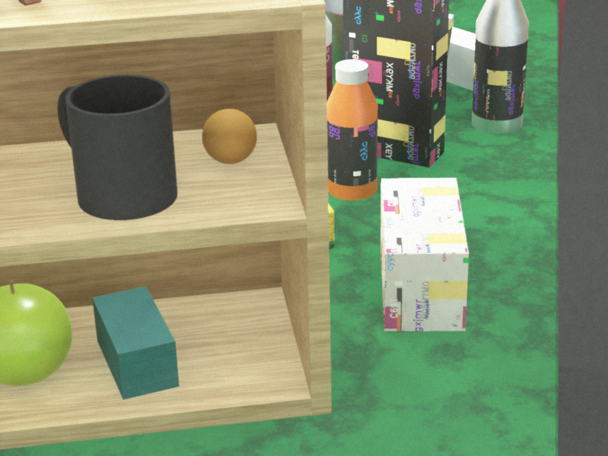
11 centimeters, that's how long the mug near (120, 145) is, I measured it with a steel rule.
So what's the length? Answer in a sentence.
I'll go with the given 11 centimeters.
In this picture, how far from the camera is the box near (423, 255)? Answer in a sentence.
It's 108.8 centimeters away.
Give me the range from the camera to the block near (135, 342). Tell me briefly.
Depth: 101.4 centimeters.
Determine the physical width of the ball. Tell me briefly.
4.2 centimeters wide.
